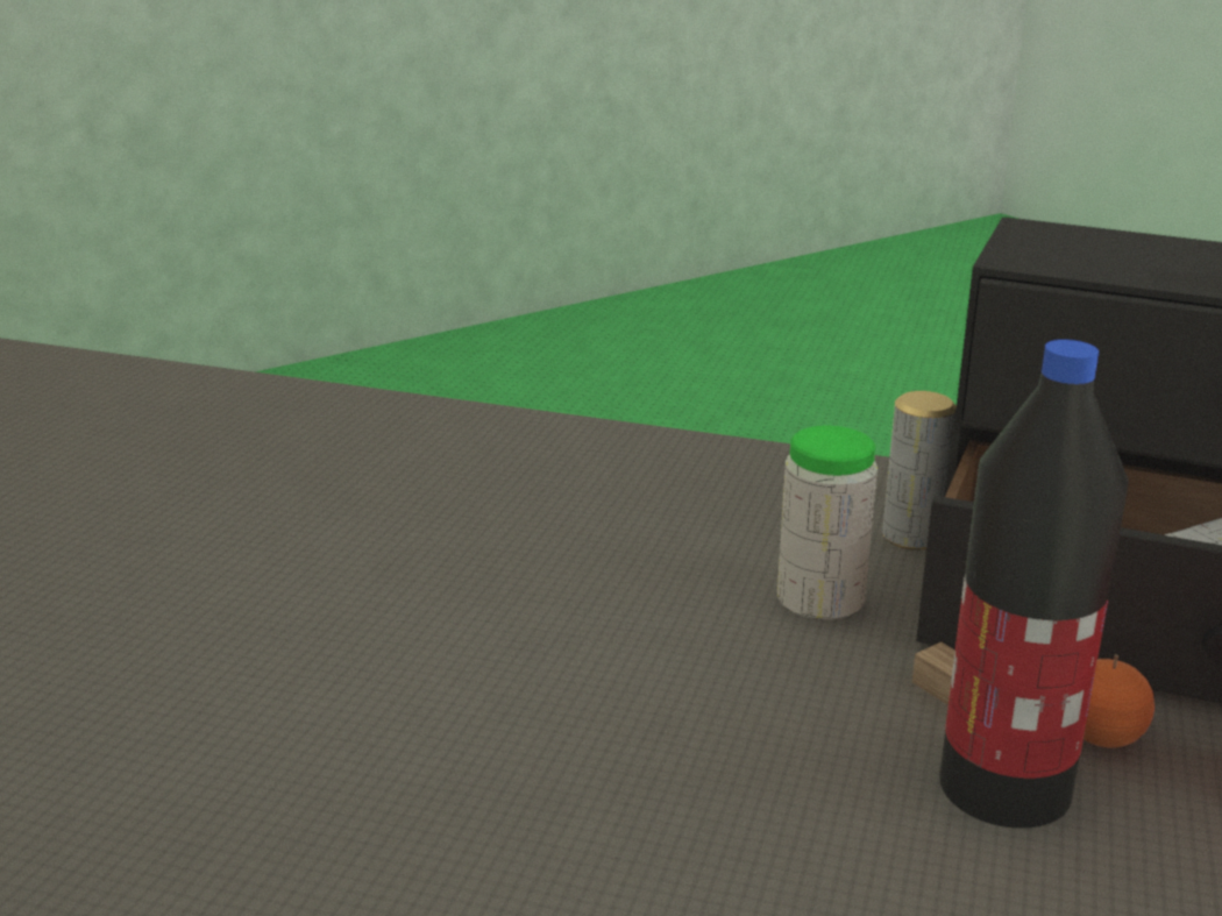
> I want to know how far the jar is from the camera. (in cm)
roughly 107 centimetres
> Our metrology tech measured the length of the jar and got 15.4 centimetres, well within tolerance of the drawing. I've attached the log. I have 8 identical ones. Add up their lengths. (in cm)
123.2 centimetres
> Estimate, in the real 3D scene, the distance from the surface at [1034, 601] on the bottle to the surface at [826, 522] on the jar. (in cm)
roughly 27.2 centimetres
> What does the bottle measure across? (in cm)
roughly 8.6 centimetres
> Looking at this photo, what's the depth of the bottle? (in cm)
roughly 82.1 centimetres
